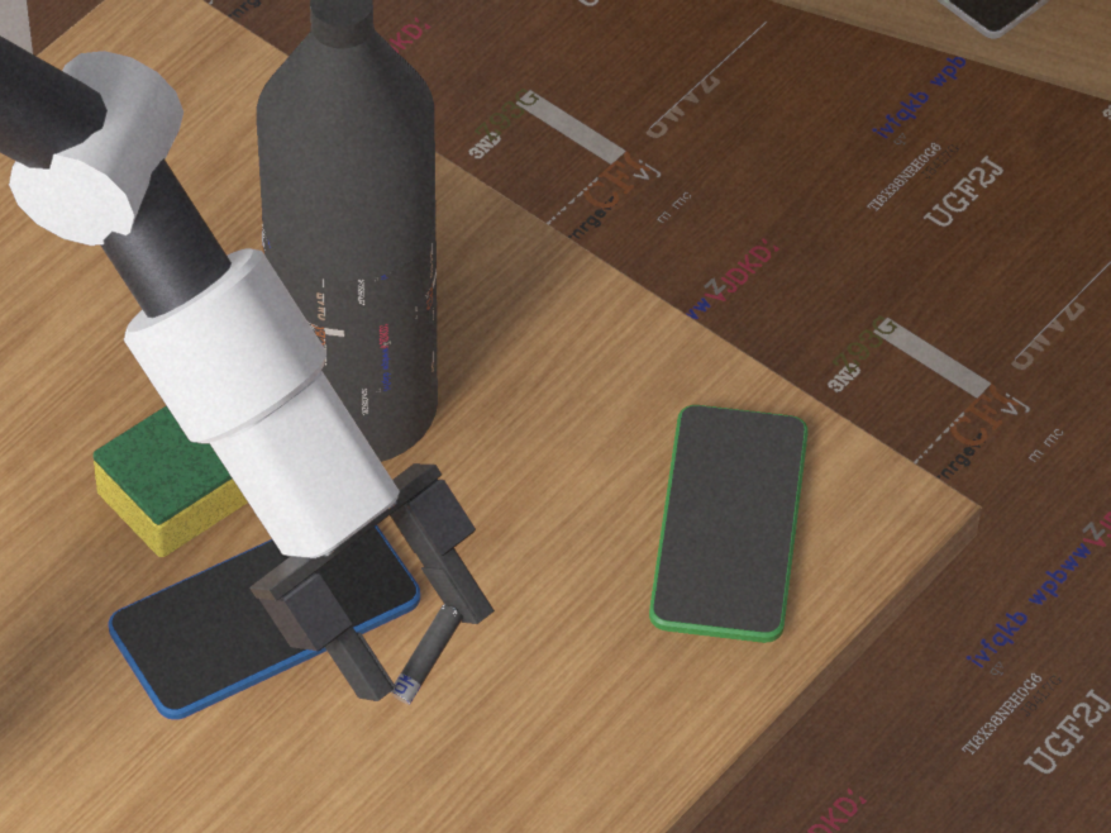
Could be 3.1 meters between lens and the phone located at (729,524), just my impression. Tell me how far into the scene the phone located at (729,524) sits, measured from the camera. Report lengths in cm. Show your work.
Physical size ≈ 6.9 cm
Edge pixels: (663, 515), (795, 531)
Apparent size = √((795 - 663)² + (531 - 515)²) = 133 px
Focal length ≈ 4300 px
Depth = focal length × physical size / apparent size = 4300 × 6.9 / 133 = 223.1 cm
